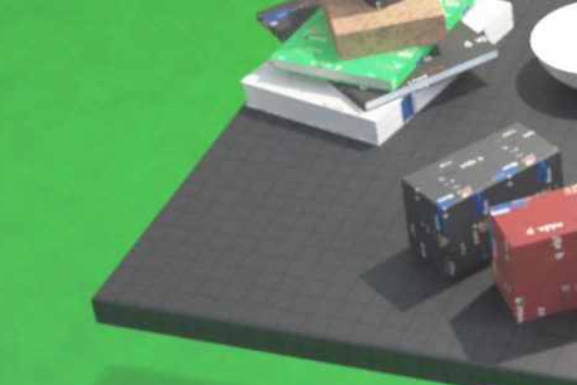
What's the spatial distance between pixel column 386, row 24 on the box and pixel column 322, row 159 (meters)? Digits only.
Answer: 0.14
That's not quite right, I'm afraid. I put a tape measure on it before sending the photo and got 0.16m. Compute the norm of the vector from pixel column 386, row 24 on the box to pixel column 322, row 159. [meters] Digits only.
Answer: 0.16
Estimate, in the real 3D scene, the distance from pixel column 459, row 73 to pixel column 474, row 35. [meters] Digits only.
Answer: 0.06
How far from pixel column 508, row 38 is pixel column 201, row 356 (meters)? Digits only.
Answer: 1.2
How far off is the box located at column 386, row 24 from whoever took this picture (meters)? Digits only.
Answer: 2.14
